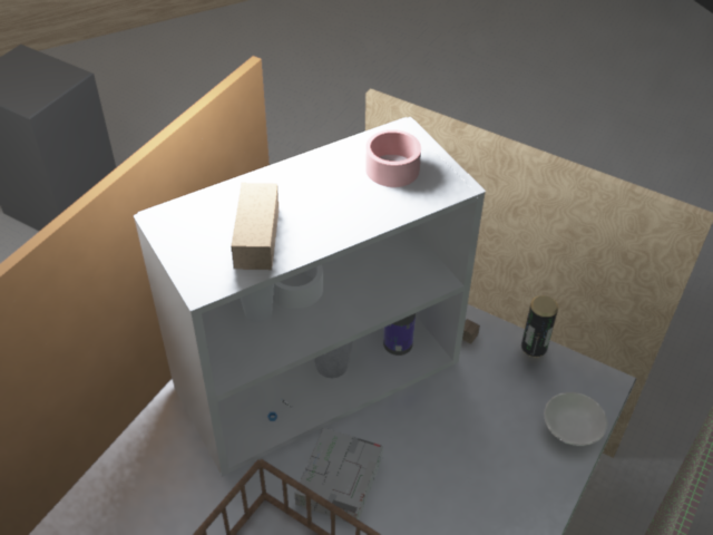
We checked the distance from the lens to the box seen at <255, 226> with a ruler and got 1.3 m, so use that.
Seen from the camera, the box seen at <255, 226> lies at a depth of 1.3 m.
